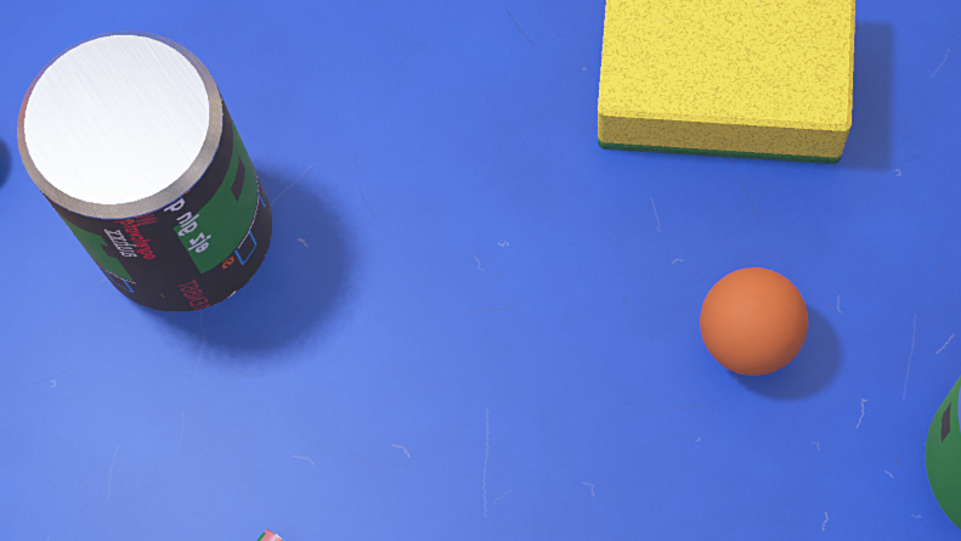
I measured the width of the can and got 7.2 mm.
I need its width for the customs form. Roughly 7.2cm. The 7.2 mm figure must have the wrong number or unit.
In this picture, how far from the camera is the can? approx. 62.5cm
